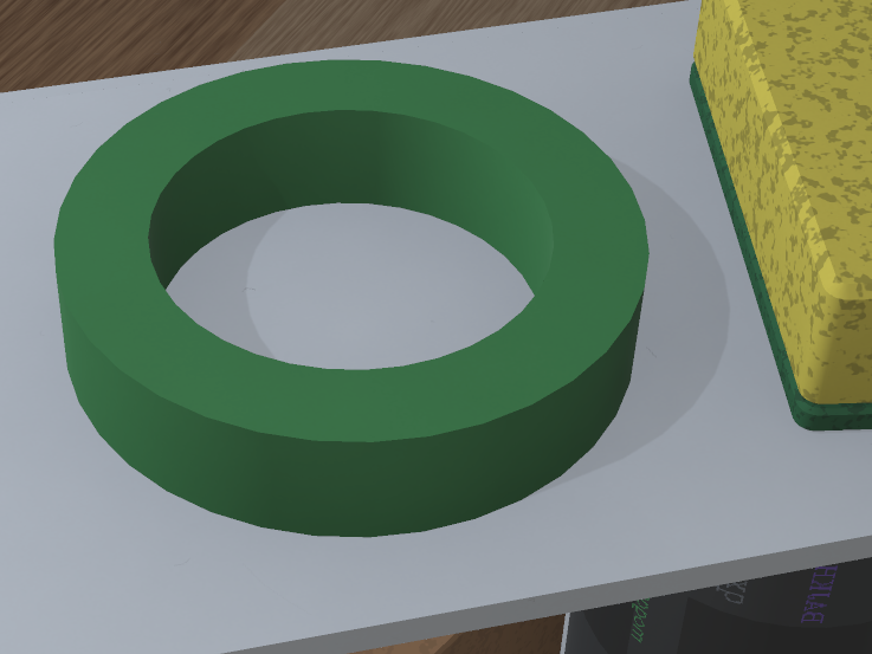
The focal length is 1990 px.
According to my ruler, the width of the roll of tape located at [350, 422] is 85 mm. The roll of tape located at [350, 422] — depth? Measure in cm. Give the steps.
Actual size = 8.5 cm (your figure)
Endpoints: (59, 298), (641, 298)
Size in the image = 641 - 59 = 582 px
Distance from the camera = focal length * actual size / size in the image = 1990 * 8.5 / 582 = 29.1 cm
